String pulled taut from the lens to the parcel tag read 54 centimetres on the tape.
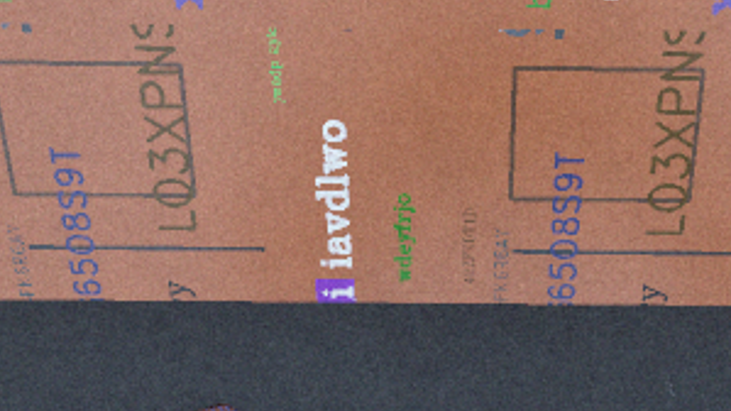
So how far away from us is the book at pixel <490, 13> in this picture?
Around 14 centimetres
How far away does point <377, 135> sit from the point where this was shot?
Around 15 centimetres
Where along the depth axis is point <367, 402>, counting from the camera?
Around 19.9 centimetres
